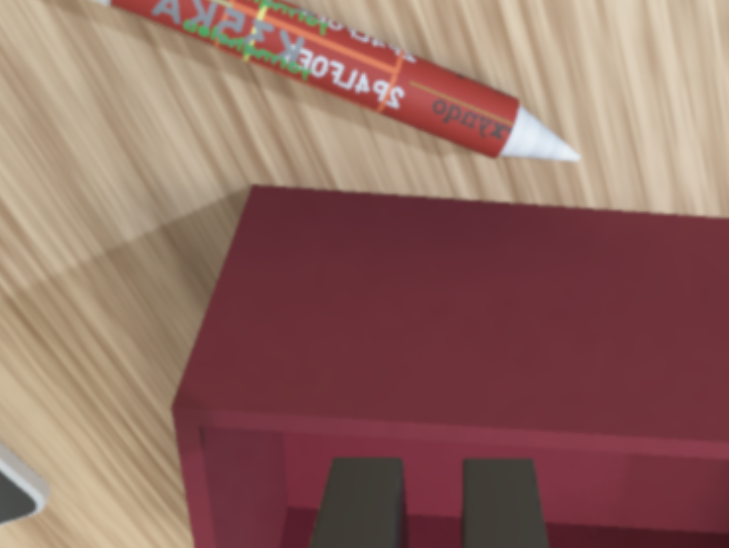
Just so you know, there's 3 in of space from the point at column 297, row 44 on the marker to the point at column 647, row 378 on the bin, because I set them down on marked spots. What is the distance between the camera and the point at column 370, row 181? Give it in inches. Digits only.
7

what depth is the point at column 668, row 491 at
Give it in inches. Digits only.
9

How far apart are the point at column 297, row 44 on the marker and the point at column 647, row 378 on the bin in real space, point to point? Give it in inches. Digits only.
3

